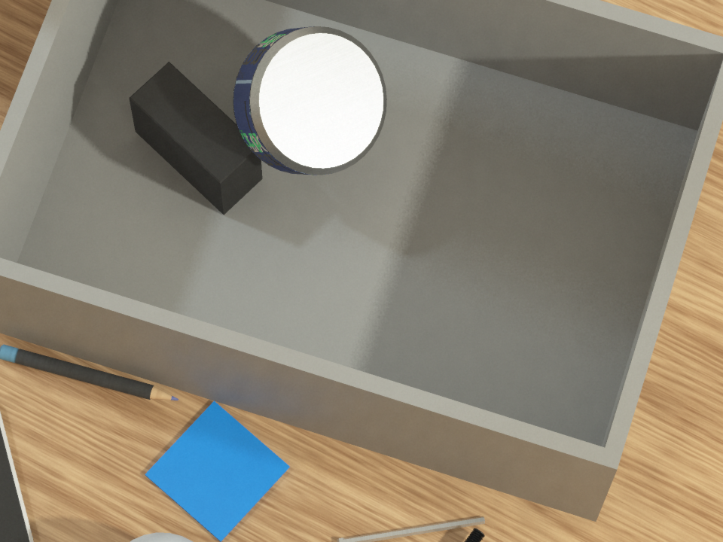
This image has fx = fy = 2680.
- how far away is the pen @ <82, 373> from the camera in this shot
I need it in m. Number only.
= 1.56
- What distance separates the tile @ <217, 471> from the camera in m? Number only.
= 1.55
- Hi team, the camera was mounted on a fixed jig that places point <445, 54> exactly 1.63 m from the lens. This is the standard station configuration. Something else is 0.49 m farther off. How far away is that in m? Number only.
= 2.12
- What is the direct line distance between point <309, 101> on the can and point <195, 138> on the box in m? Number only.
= 0.07
